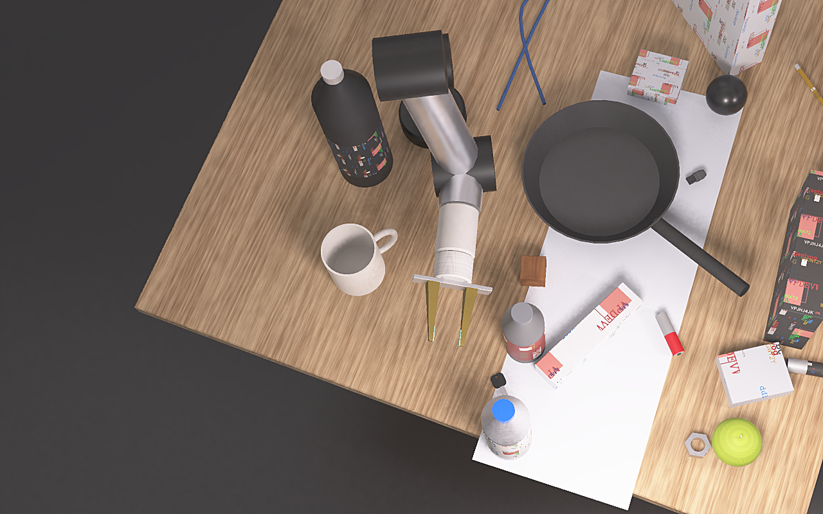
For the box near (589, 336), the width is 0.05m.
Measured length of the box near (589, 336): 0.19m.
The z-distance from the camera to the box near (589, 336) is 1.77m.
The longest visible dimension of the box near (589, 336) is 0.19m.
